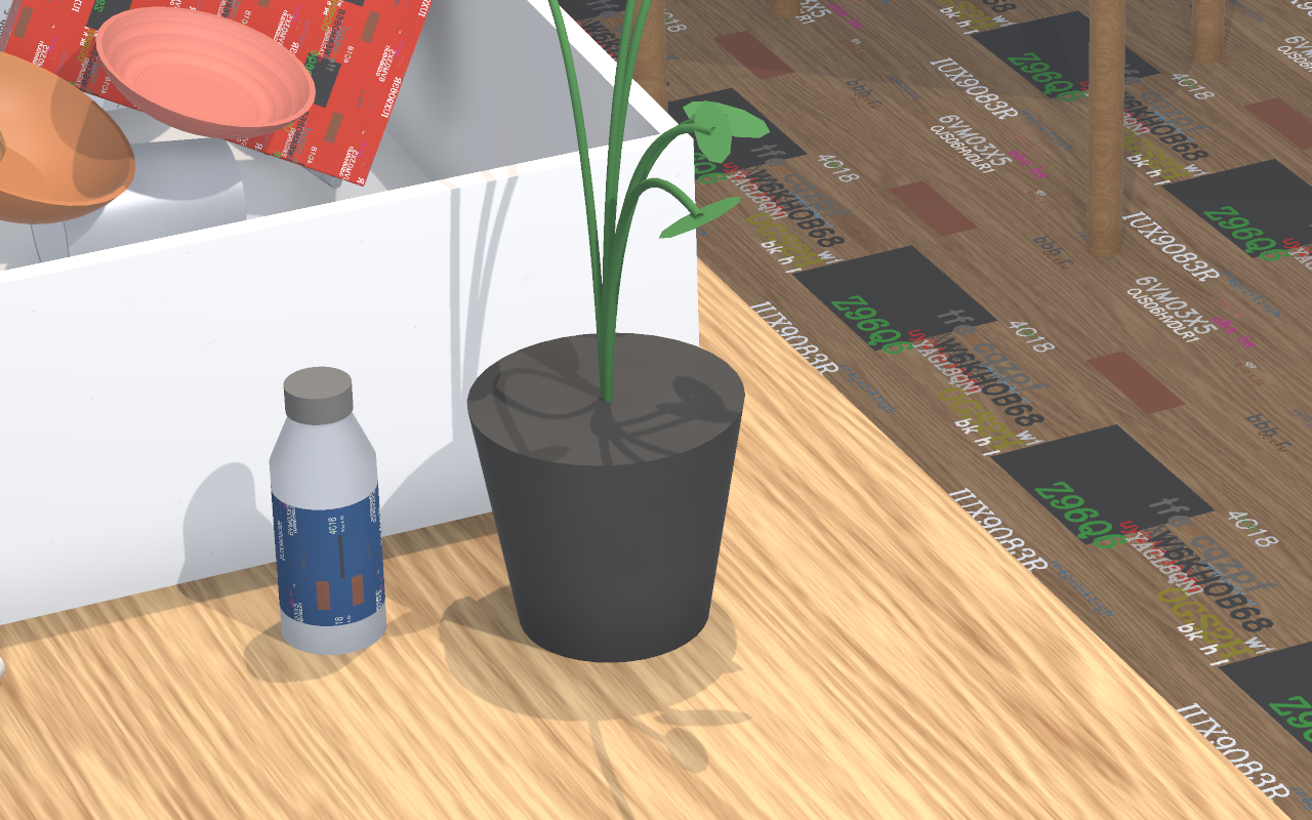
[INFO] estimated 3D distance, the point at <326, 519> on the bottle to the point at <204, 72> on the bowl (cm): 39
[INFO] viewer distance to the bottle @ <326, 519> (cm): 229
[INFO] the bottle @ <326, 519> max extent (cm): 13
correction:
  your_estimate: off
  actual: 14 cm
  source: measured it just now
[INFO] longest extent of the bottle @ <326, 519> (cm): 14
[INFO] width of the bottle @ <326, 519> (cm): 5
